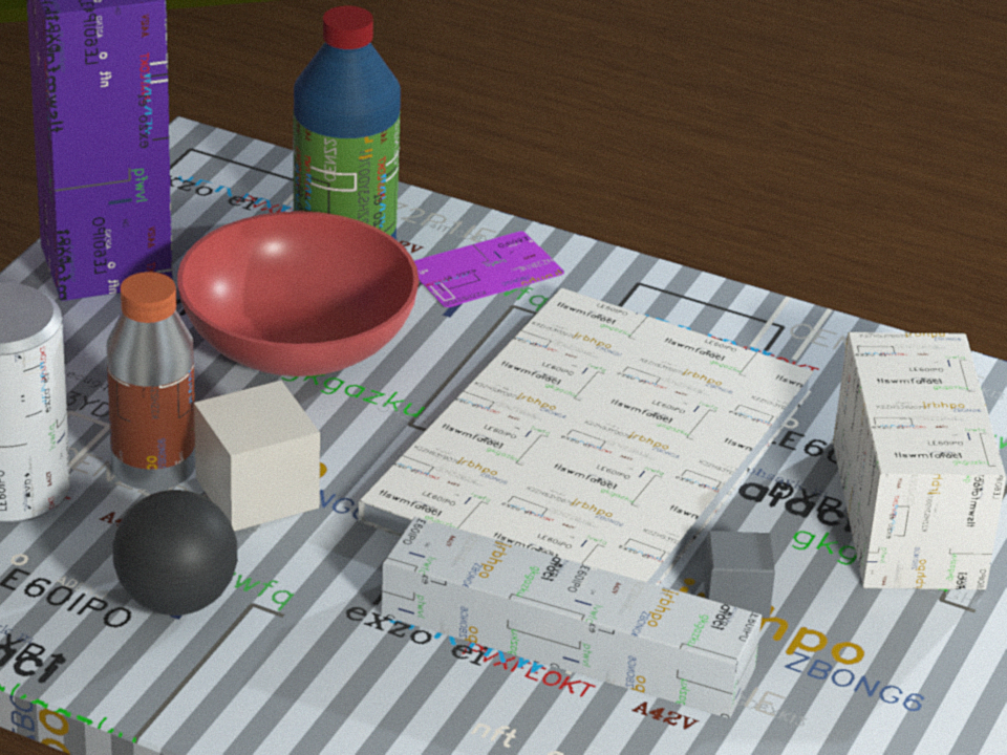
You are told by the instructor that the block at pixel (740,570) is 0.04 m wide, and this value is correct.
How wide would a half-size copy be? 0.02 m
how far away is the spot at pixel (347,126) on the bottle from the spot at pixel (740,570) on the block roughly 0.42 m
